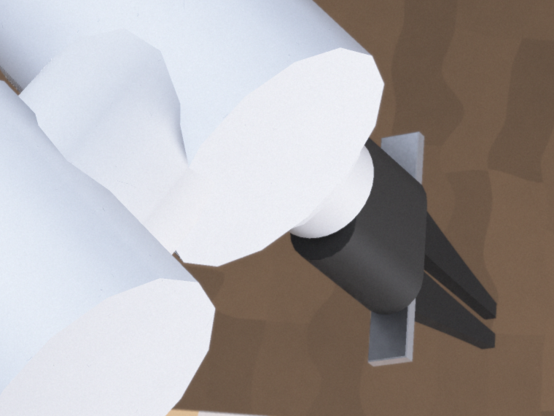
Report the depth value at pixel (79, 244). 0.908m.
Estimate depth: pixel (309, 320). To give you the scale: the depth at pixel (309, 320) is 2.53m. 2.53m.
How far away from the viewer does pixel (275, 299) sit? 2.544m.
